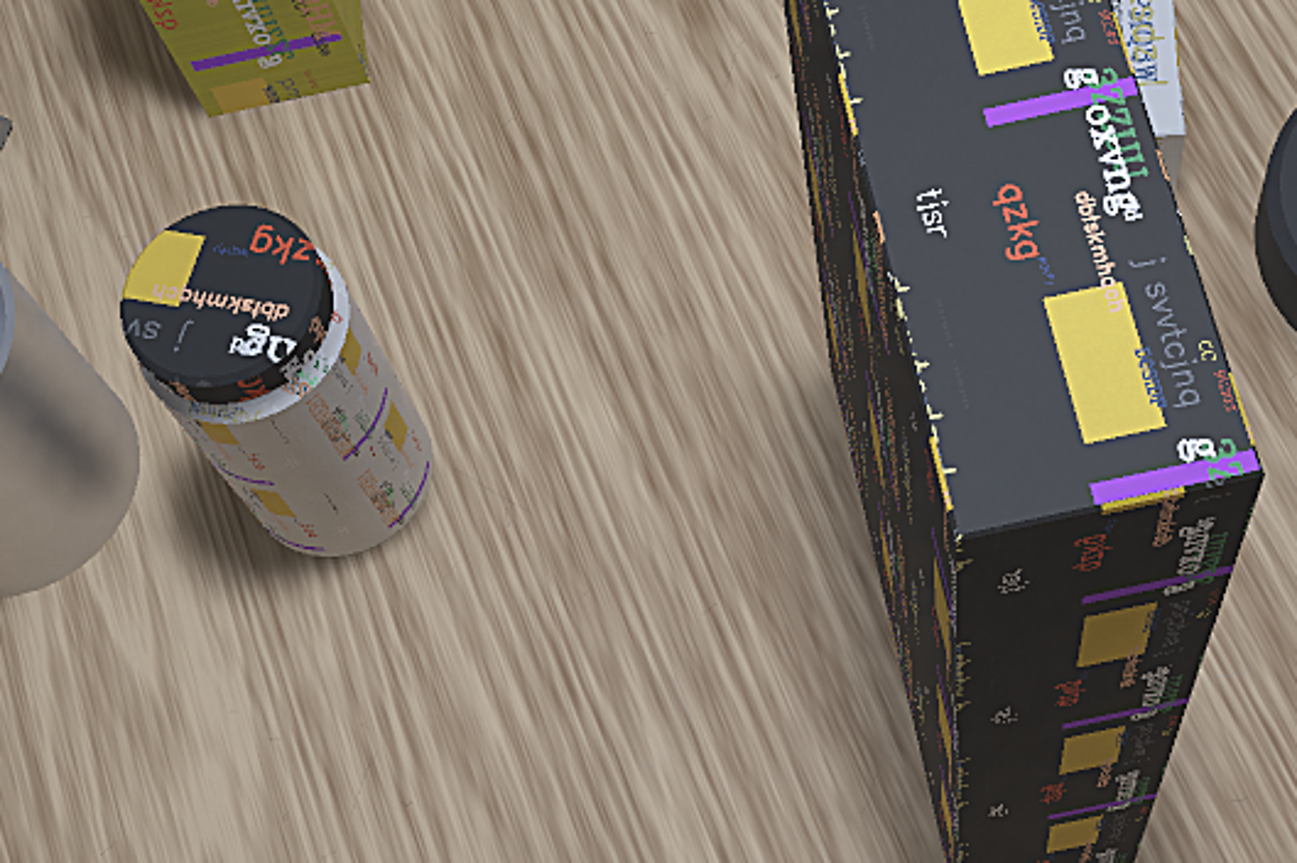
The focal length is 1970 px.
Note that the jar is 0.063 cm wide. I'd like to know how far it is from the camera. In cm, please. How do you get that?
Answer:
0.063 cm can't be right, so I'll go by the picture.
Real span ≈ 6.3 cm
Opposite edges: (199, 447), (362, 313)
Span in pixels = √((362 - 199)² + (447 - 313)²) = 211 px
Depth = focal length · real span / span in pixels = 1970 · 6.3 / 211 = 58.8 cm
